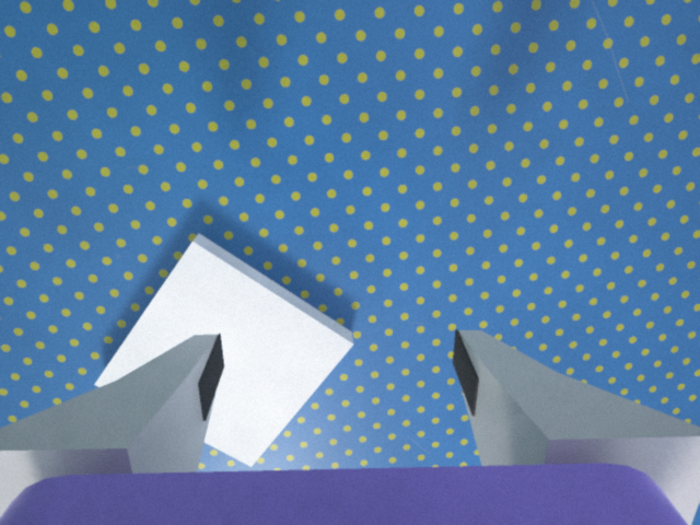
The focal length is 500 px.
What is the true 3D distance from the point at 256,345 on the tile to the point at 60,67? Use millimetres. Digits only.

104

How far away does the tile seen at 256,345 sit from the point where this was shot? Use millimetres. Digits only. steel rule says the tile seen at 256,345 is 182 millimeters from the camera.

182

